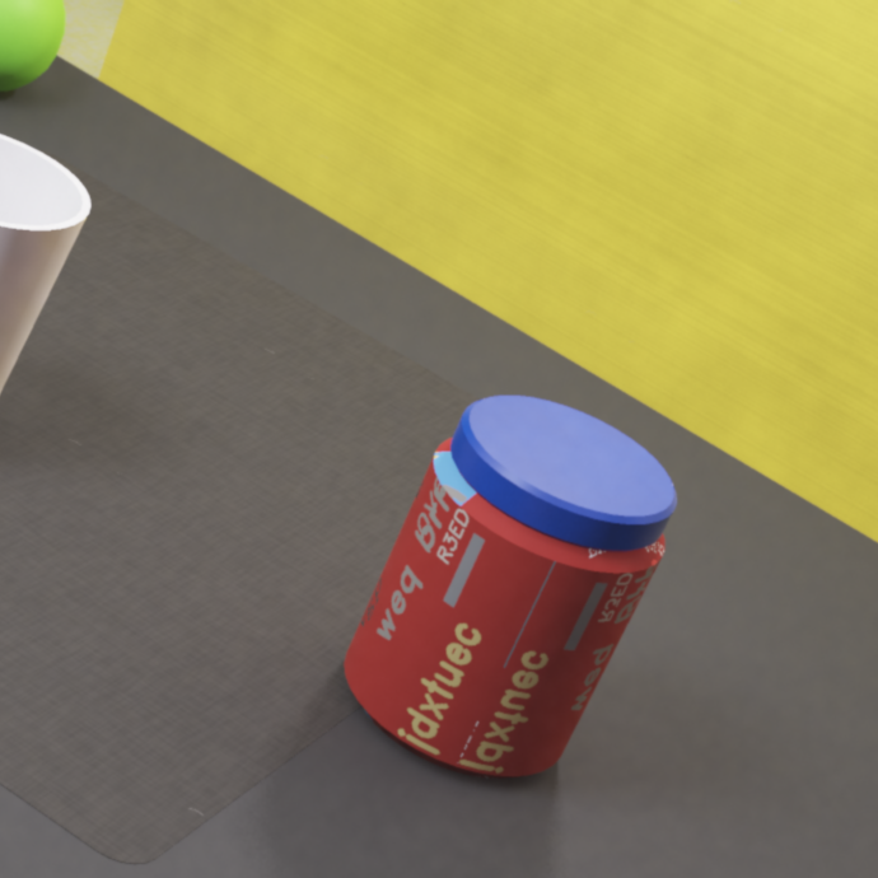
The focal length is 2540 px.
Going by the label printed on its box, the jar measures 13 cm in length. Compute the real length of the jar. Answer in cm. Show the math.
Physical size ≈ 13.0 cm (as stated)
There's nothing to calculate: the length is 13.0 cm.
